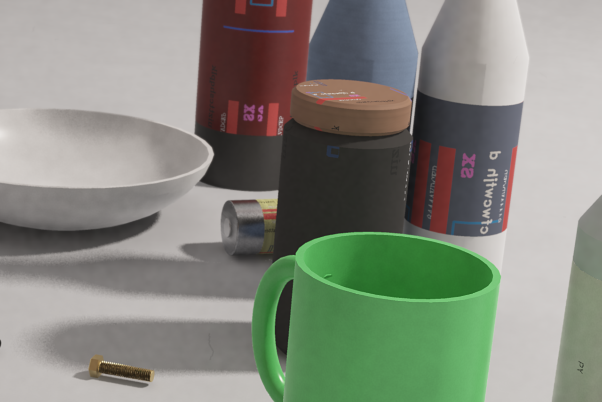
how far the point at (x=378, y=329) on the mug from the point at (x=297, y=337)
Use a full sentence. A string stretched from the point at (x=378, y=329) on the mug to the point at (x=297, y=337) would measure 1.6 inches.
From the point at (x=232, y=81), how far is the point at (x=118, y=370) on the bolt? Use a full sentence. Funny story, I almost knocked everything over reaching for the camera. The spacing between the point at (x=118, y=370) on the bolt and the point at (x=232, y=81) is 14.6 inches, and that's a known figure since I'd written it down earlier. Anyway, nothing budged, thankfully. In the real scene, the point at (x=118, y=370) on the bolt and the point at (x=232, y=81) are separated by 14.6 inches, point to point.
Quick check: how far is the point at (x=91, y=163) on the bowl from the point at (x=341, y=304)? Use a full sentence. The point at (x=91, y=163) on the bowl and the point at (x=341, y=304) are 20.7 inches apart.
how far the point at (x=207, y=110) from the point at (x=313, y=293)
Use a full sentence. A string stretched from the point at (x=207, y=110) to the point at (x=313, y=293) would measure 20.1 inches.
